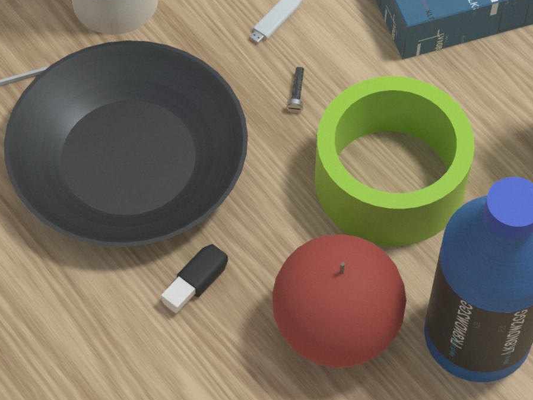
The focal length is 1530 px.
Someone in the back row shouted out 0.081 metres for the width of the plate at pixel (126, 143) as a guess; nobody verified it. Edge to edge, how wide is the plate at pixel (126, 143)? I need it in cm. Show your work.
Depth ≈ 98.0 cm
Opposite edges: (4, 156), (246, 130)
Size in pixels = √((246 - 4)² + (156 - 130)²) = 243 px
True size = depth · size in pixels / focal length = 98.0 · 243 / 1530 = 15.6 cm
